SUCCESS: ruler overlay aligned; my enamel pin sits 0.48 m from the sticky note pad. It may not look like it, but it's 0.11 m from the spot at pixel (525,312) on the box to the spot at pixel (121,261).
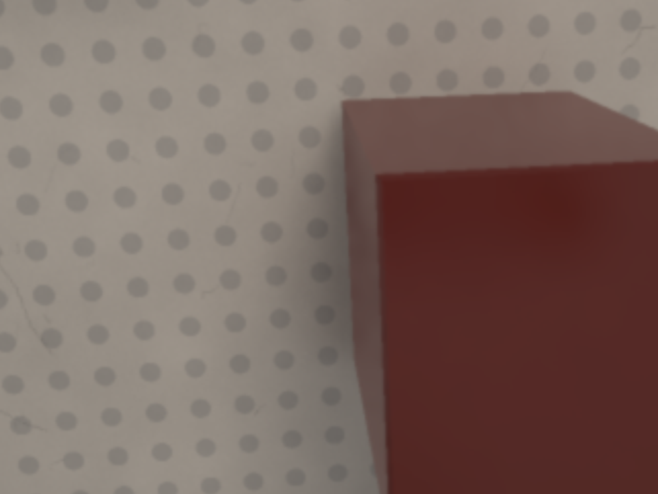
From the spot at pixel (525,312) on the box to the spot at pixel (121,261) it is 0.11 m.
